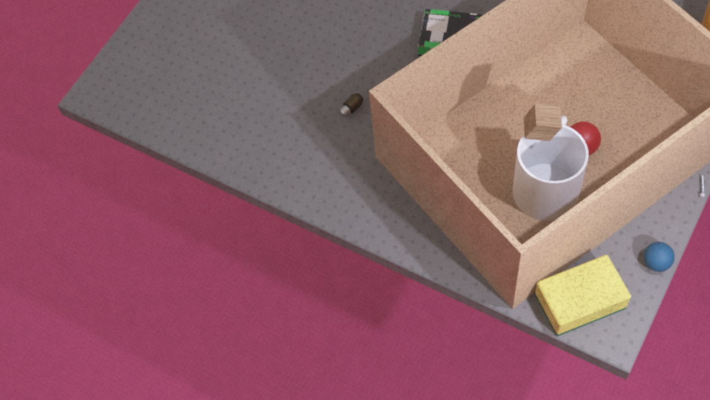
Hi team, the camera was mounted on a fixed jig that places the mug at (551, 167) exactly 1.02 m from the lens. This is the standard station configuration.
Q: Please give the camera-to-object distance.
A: 1.02 m
